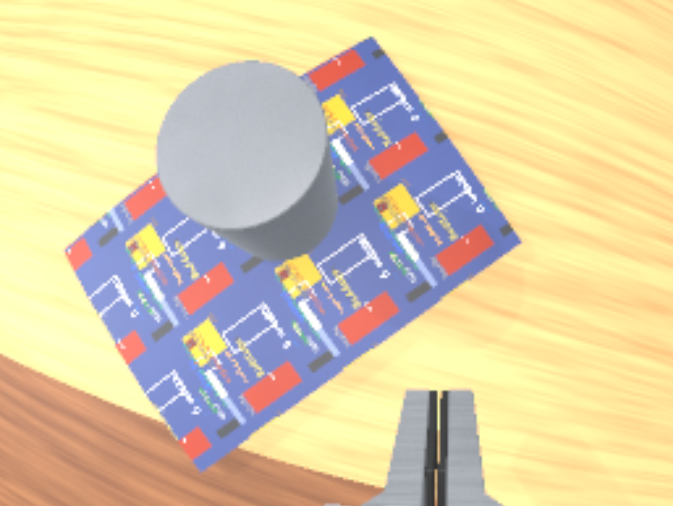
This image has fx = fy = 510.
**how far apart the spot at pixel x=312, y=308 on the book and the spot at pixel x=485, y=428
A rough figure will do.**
10 centimeters

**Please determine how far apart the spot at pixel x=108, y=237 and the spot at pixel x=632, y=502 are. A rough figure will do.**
29 centimeters

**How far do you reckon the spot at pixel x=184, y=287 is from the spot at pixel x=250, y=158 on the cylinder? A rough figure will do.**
10 centimeters

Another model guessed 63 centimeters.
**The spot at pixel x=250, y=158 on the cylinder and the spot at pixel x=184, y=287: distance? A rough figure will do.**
10 centimeters

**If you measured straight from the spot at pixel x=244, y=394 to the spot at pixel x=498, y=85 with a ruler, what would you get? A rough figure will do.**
19 centimeters

